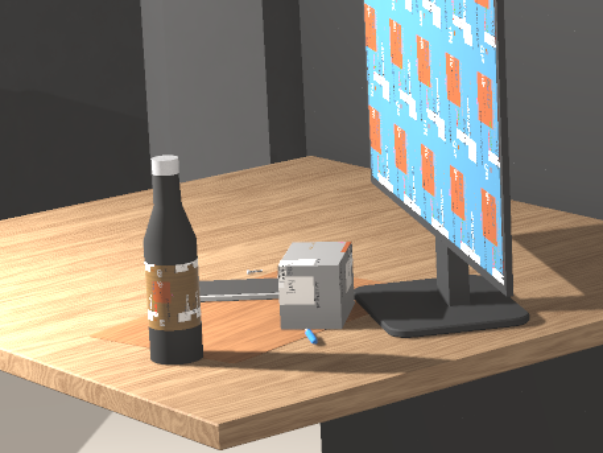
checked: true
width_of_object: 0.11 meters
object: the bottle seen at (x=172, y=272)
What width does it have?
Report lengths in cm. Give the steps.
Physical span: about 11.0 cm (your figure)
Answer: 11.0 cm
